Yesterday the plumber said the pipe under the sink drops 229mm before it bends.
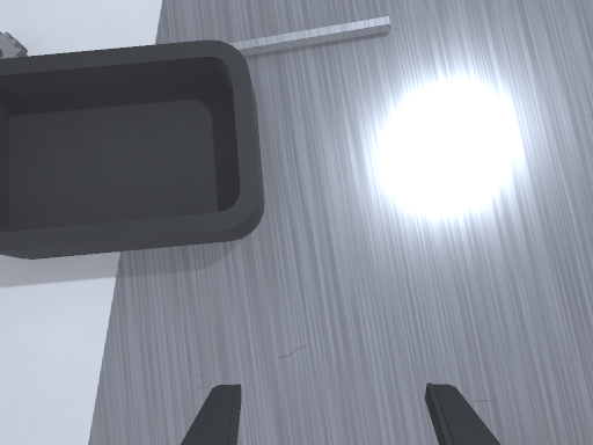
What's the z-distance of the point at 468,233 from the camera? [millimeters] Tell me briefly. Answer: It's 235mm away.
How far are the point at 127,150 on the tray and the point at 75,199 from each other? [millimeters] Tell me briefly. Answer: Straight line: 31mm.
